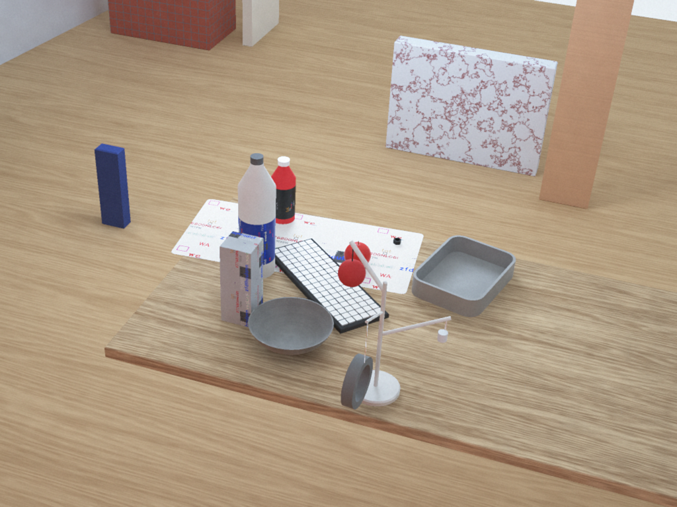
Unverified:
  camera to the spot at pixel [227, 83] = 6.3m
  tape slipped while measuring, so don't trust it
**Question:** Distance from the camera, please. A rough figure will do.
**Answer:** ~5.1m.

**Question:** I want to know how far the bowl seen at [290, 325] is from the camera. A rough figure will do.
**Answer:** ~2.2m.

